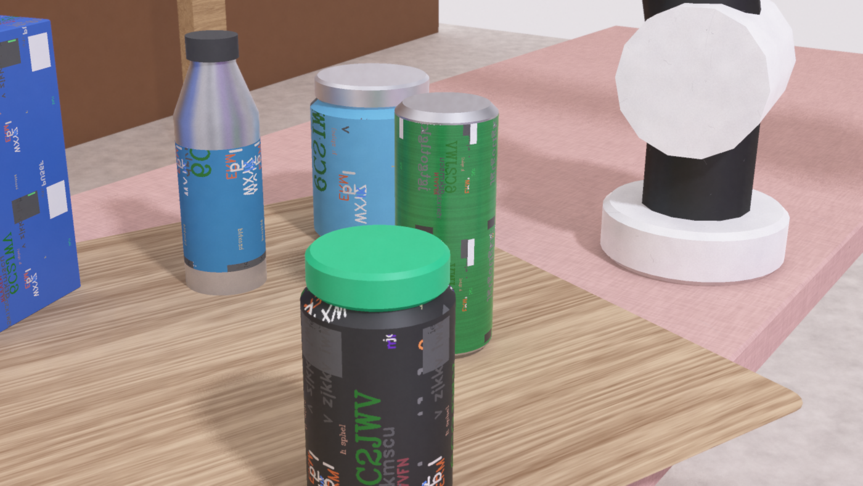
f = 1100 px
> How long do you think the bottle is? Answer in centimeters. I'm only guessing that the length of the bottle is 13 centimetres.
Approx. 15.6 centimetres
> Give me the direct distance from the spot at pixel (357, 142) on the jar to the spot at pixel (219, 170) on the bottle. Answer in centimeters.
Approx. 10.2 centimetres
